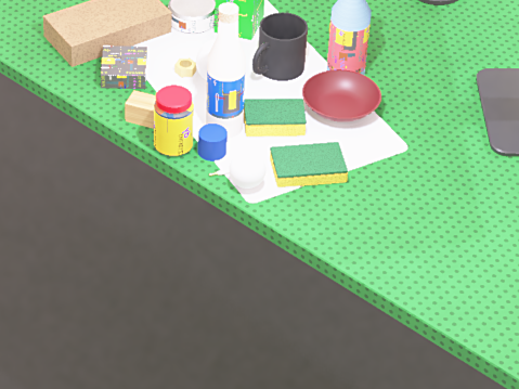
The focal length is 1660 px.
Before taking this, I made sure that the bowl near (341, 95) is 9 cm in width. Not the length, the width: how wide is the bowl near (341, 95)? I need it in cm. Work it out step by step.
Physical size ~ 9.0 cm (as stated)
So the width is 9.0 cm.
